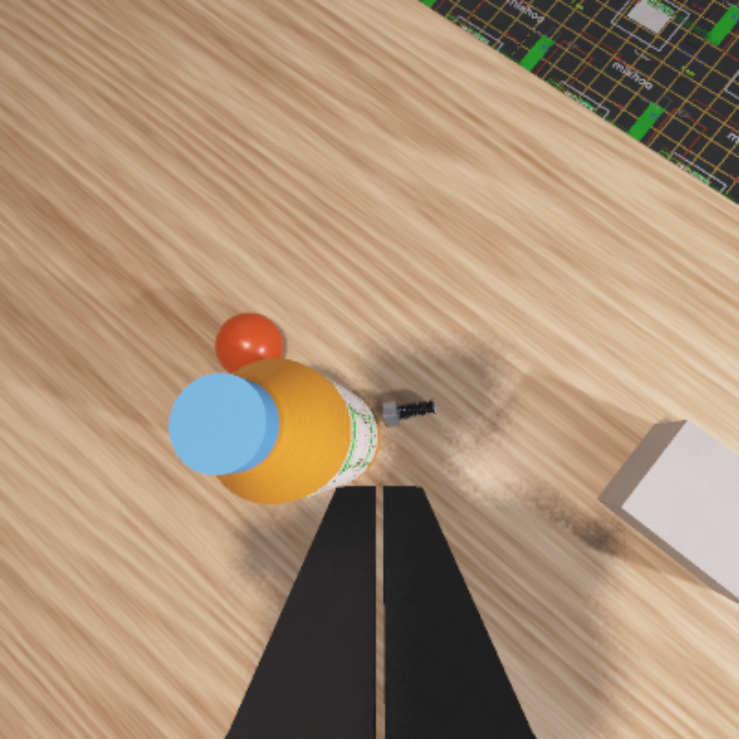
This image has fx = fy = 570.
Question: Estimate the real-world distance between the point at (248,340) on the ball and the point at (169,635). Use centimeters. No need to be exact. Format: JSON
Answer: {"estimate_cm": 18}

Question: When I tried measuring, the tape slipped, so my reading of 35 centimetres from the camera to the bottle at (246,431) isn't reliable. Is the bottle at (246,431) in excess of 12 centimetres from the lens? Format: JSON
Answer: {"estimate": true}

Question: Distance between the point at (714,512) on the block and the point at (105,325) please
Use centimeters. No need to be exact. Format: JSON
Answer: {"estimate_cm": 36}

